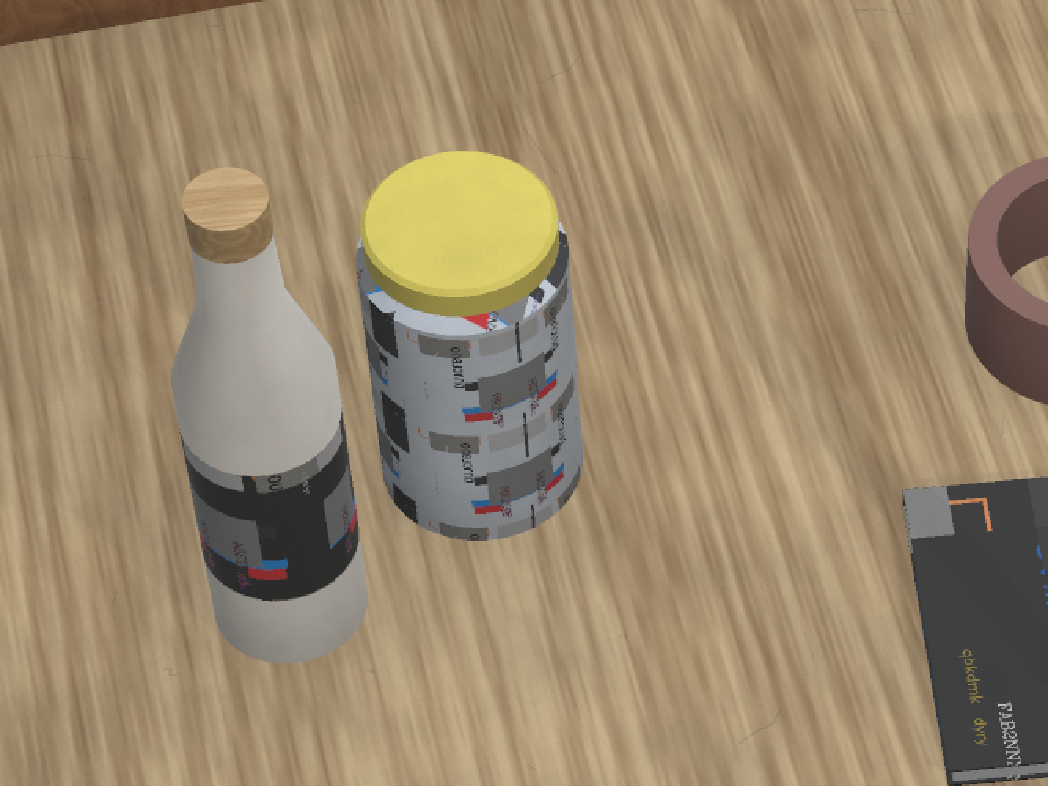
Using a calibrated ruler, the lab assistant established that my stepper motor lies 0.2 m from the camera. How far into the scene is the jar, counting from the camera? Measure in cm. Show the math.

Physical size ≈ 7.8 cm
Opposite edges: (369, 358), (574, 332)
Apparent size = √((574 − 369)² + (358 − 332)²) = 207 px
Focal length ≈ 4170 px
Distance from the camera = focal length × physical size ÷ apparent size = 4170 × 7.8 ÷ 207 = 157.1 cm
